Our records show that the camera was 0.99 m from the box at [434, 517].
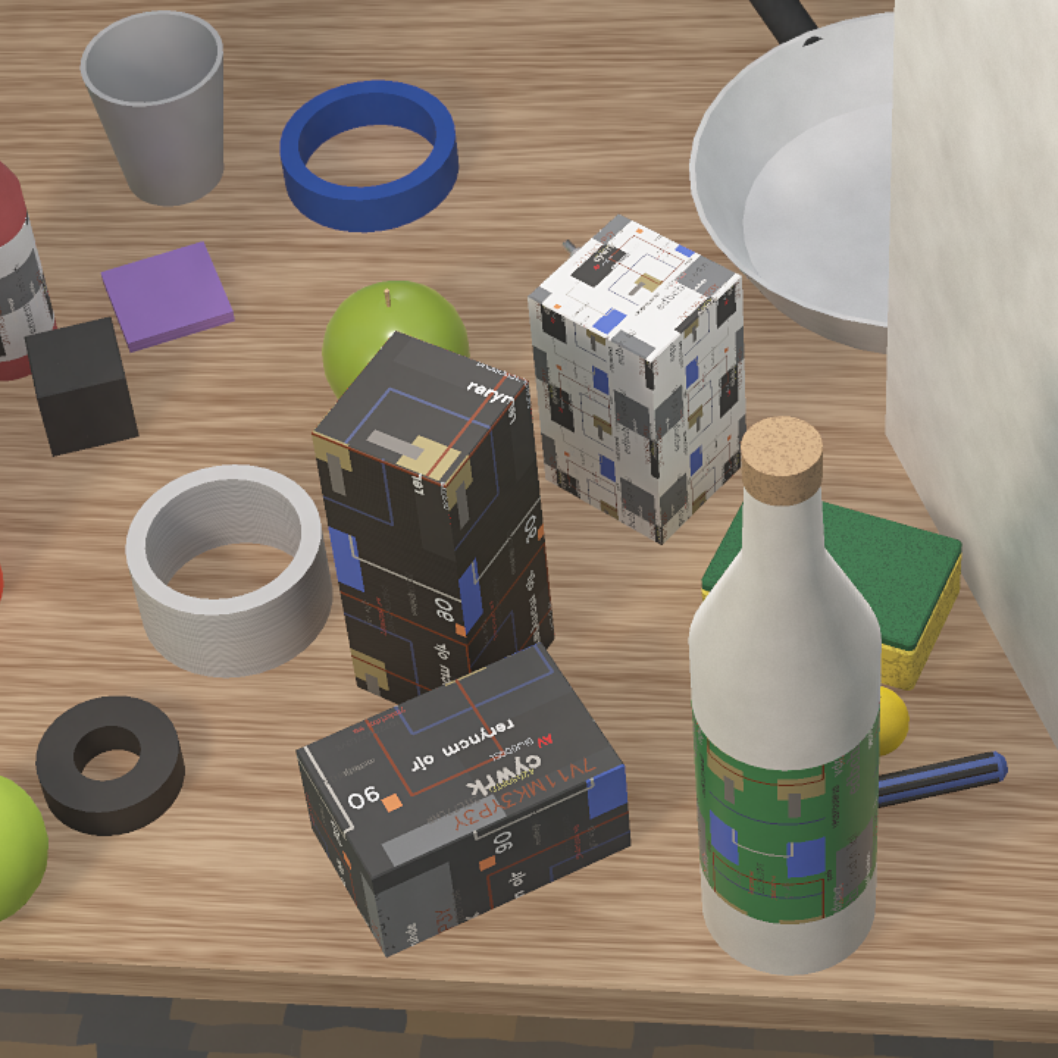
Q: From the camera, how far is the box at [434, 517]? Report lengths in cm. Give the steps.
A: Distance = 99.0 cm (from the question)
Answer: 99.0 cm
